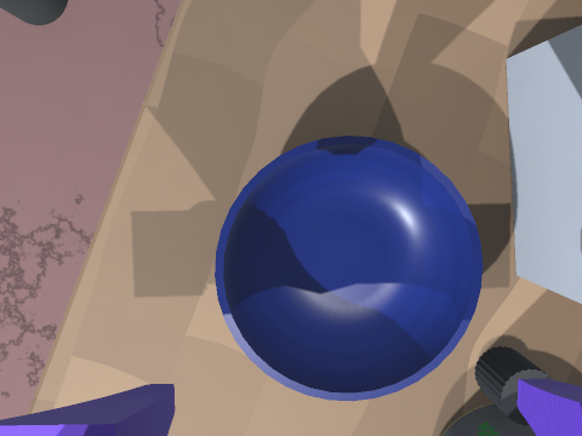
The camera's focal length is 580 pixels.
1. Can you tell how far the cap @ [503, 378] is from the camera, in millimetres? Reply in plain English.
The depth of the cap @ [503, 378] is 215 millimetres.
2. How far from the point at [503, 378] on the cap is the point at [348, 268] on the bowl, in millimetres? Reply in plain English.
Measured in 3D, the distance from the point at [348, 268] on the bowl to the point at [503, 378] on the cap is 70 millimetres.
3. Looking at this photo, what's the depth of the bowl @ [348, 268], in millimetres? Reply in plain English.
The bowl @ [348, 268] has a depth from the camera of 230 millimetres.
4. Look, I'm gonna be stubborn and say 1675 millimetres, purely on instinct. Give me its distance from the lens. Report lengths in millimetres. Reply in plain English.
The distance from the camera to the bowl @ [348, 268] is 230 millimetres.
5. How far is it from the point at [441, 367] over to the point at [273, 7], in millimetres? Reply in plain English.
Measured point to point, the point at [441, 367] and the point at [273, 7] are 160 millimetres apart.
